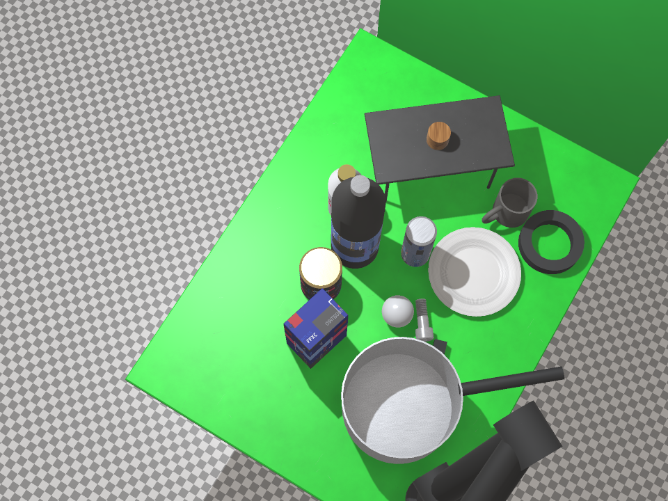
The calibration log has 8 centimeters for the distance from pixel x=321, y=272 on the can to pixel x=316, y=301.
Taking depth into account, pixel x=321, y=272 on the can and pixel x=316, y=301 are 8 centimeters apart.
